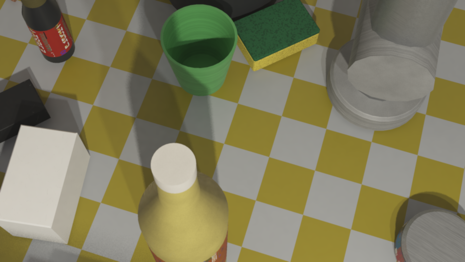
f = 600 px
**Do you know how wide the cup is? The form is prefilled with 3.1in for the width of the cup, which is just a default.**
3.4in

